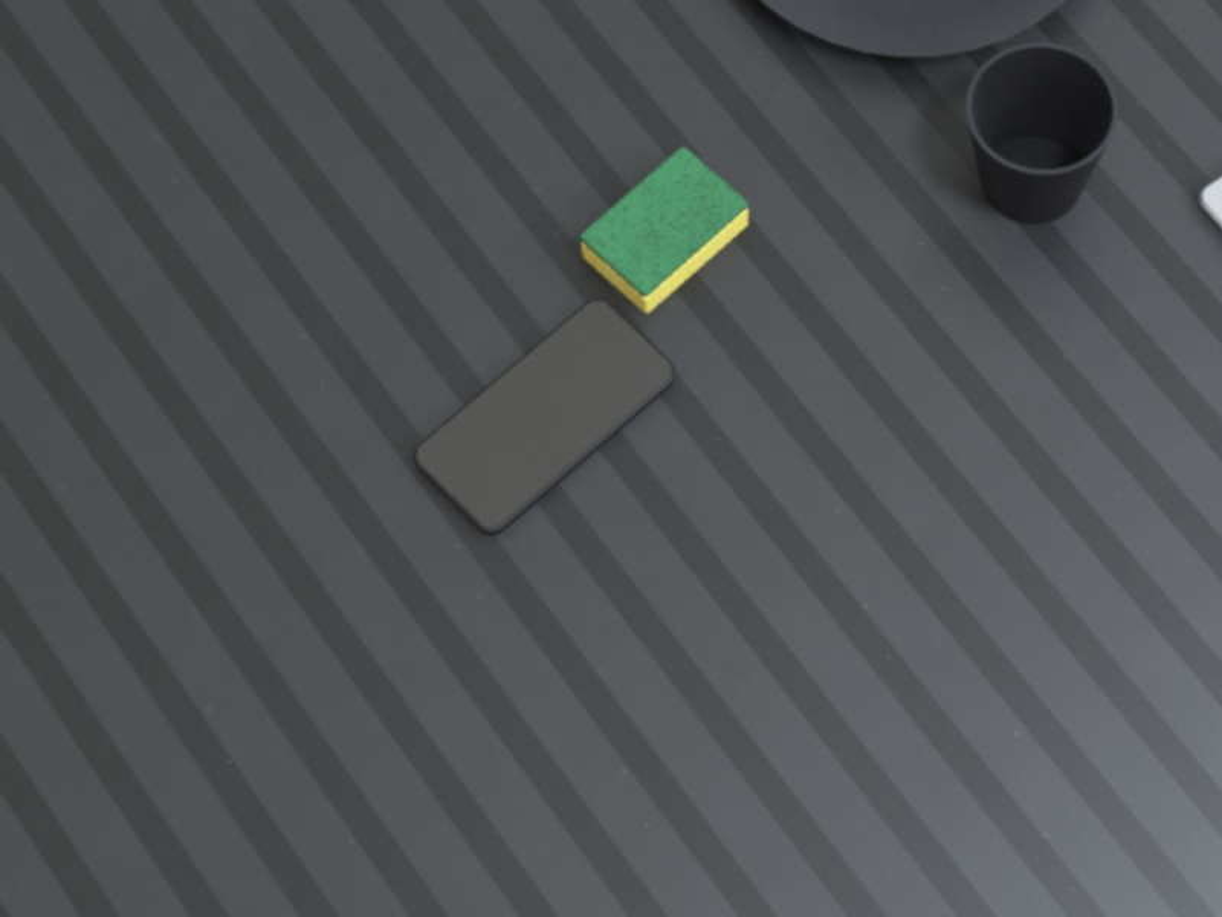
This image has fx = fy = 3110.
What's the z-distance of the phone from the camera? 180 centimetres
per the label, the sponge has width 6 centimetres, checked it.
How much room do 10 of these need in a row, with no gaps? 60 centimetres
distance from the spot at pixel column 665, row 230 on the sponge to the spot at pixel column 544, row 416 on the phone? 13 centimetres
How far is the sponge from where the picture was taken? 181 centimetres
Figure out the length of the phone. 15 centimetres
